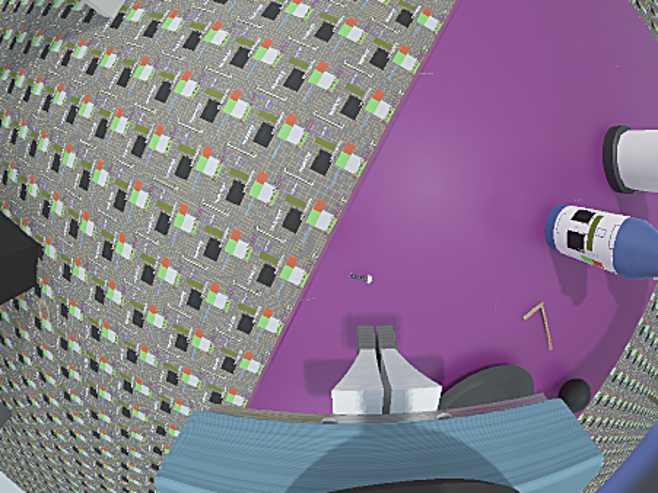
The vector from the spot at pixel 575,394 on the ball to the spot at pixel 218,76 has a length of 1.07 meters.
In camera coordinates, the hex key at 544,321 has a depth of 0.28 meters.
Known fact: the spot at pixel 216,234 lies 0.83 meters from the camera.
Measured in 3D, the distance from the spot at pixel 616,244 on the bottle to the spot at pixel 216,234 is 0.87 meters.
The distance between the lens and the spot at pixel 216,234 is 0.83 meters.
